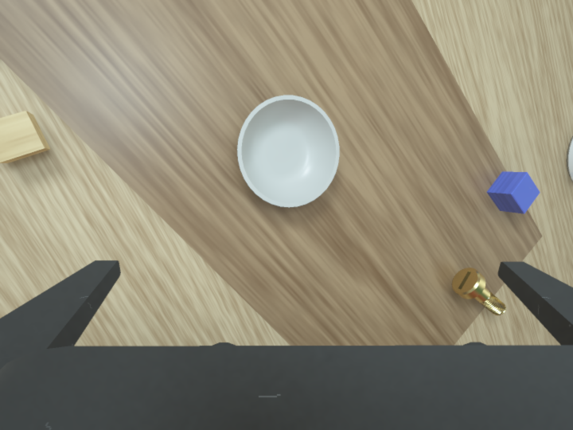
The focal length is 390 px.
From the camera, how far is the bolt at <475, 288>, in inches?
14.9
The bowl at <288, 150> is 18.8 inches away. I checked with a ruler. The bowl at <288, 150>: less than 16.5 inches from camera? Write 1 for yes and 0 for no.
0
